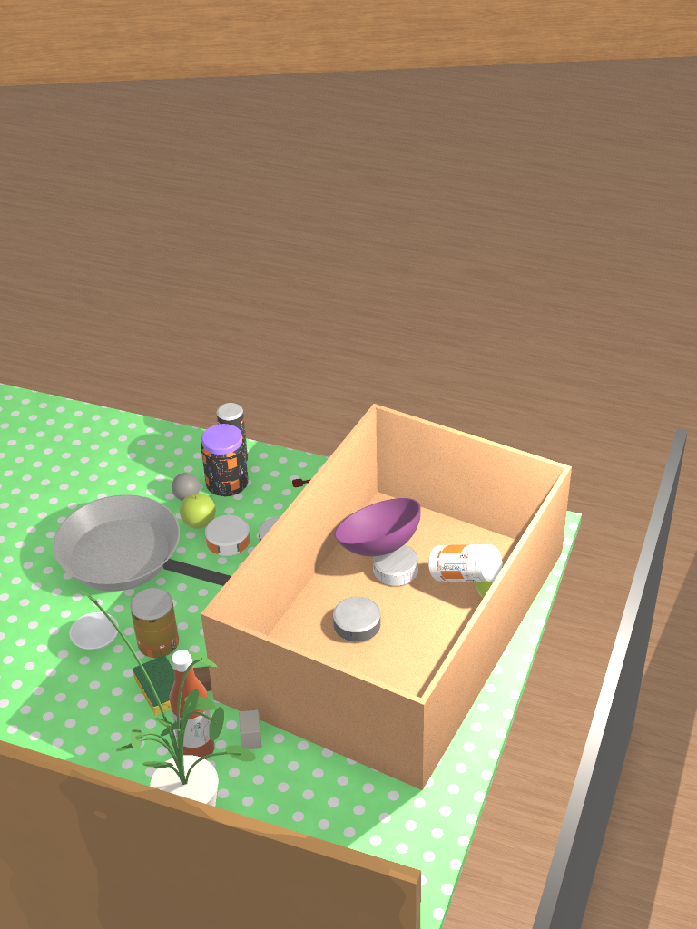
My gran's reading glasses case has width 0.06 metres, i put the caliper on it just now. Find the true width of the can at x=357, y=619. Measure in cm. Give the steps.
Distance ~ 239.3 cm
Endpoints: (333, 619), (379, 619)
Size in the image = 379 - 333 = 46 px
Focal length ~ 1350 px
True size = distance * size in the image / focal length = 239.3 * 46 / 1350 = 8.2 cm
